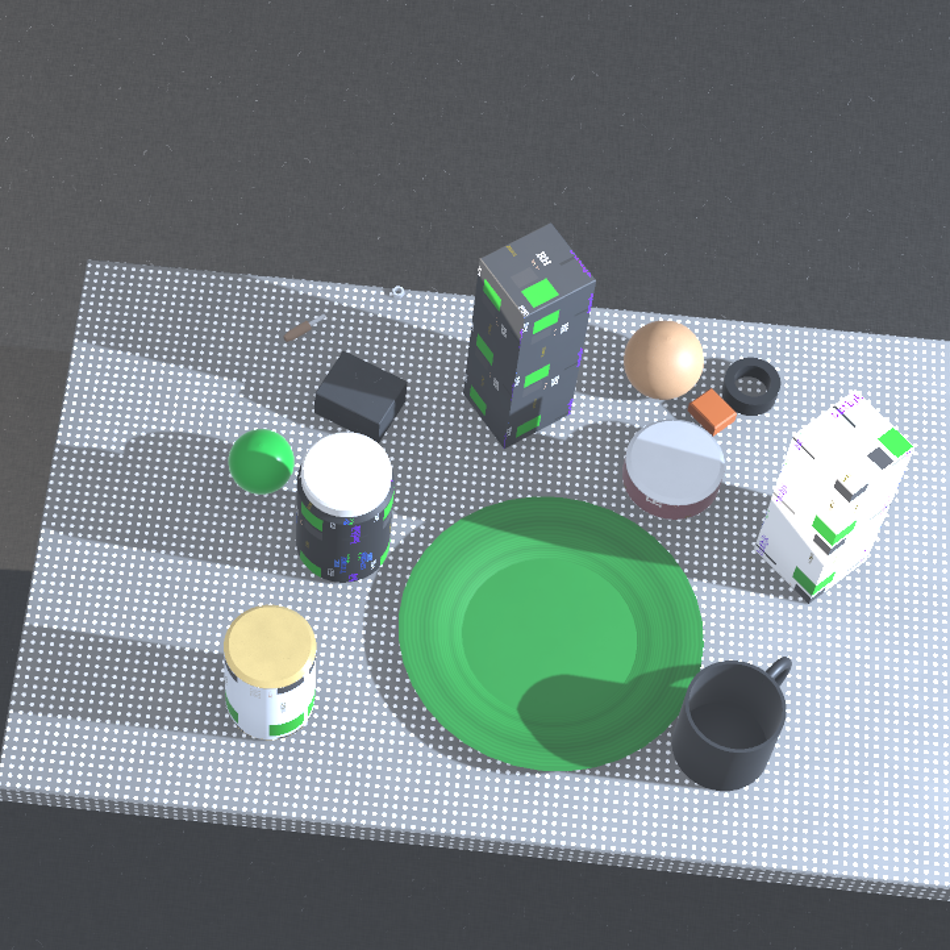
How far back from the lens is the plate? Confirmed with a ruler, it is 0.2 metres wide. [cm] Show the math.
Physical span = 20.0 cm, as given
Edge pixels: (413, 567), (683, 698)
Apparent span = √((683 - 413)² + (698 - 567)²) = 300 px
Focal length ≈ 2640 px
Distance = focal length · physical span / apparent span = 2640 · 20.0 / 300 = 176.0 cm
